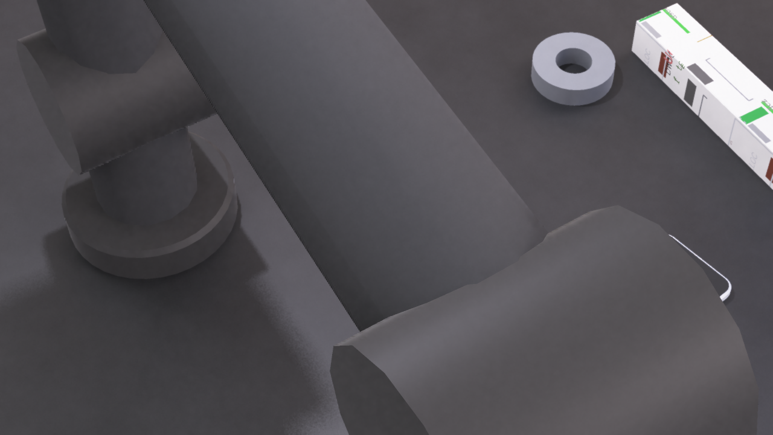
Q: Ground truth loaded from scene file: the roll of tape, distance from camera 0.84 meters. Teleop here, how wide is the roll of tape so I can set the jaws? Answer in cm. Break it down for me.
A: Distance from the camera ≈ 84.0 cm (your figure)
Edge pixels: (532, 65), (613, 72)
Span in pixels = sqrt((613 - 532)^2 + (72 - 65)^2) = 81 px
Focal length ≈ 1350 px
Real span = distance from the camera * span in pixels / focal length = 84.0 * 81 / 1350 = 5.0 cm
